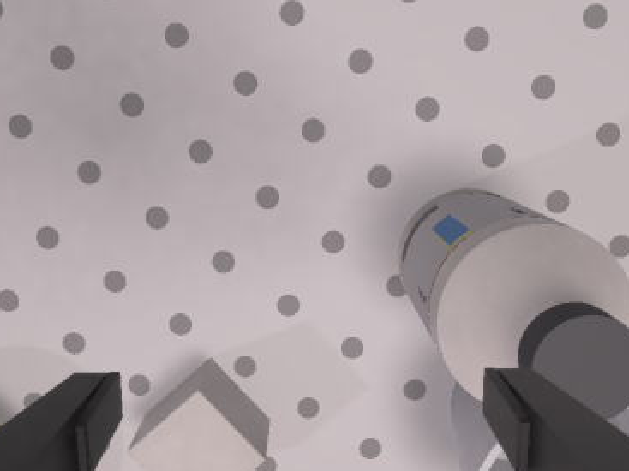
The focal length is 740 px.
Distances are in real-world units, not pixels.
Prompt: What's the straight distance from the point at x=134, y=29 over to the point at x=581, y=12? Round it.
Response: 0.19 meters

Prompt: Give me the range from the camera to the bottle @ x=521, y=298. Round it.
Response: 0.22 meters

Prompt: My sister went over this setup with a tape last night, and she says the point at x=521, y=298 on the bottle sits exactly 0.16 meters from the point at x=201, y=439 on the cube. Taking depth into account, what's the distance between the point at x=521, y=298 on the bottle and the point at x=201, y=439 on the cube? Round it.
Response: 0.16 meters

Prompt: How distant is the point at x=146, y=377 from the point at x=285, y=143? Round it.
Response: 0.13 meters

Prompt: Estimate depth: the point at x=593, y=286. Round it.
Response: 0.22 meters

